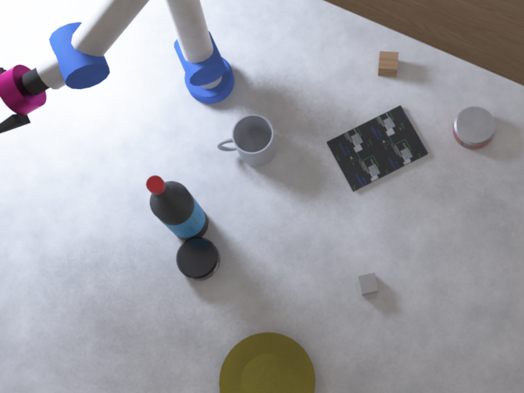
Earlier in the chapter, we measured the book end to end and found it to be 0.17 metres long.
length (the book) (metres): 0.17
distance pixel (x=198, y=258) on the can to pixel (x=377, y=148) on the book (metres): 0.42
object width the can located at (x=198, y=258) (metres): 0.09
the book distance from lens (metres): 1.63
